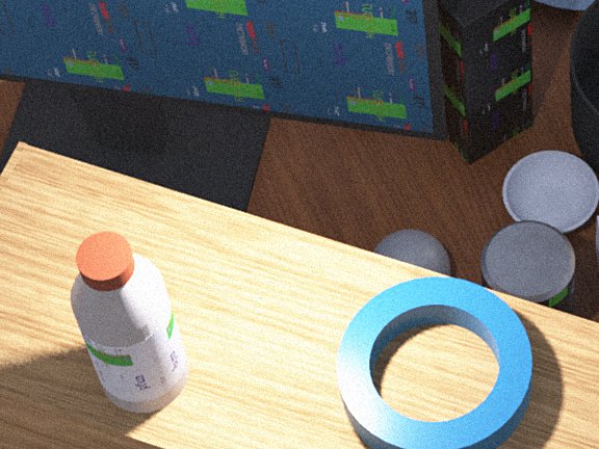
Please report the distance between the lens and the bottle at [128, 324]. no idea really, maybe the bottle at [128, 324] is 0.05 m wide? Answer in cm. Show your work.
Physical size ≈ 5.1 cm
Endpoints: (82, 336), (171, 306)
Apparent size = √((171 − 82)² + (336 − 306)²) = 94 px
Focal length ≈ 2230 px
Distance = focal length × physical size ÷ apparent size = 2230 × 5.1 ÷ 94 = 121.0 cm
